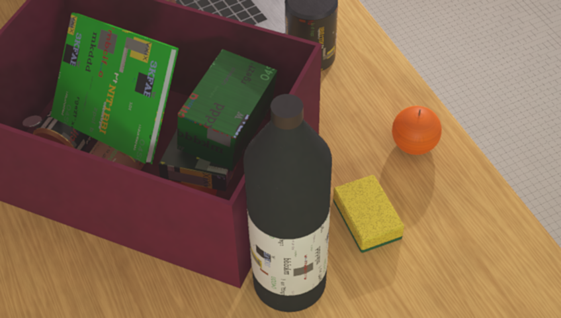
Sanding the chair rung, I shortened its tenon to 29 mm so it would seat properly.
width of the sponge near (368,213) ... 62 mm
